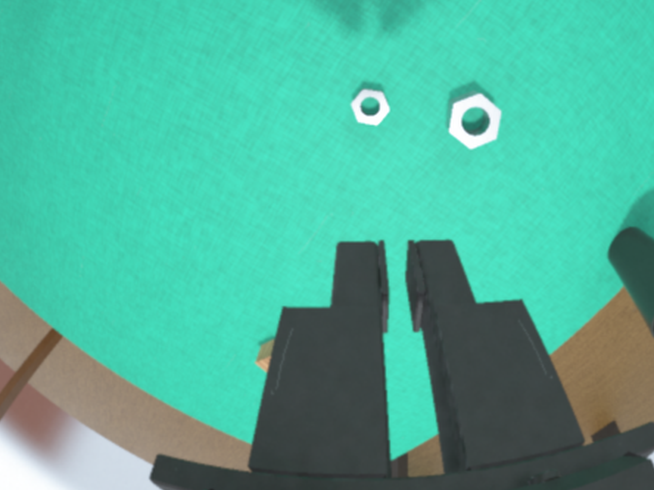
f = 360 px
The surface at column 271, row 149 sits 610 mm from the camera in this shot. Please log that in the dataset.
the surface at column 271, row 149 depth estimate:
610 mm
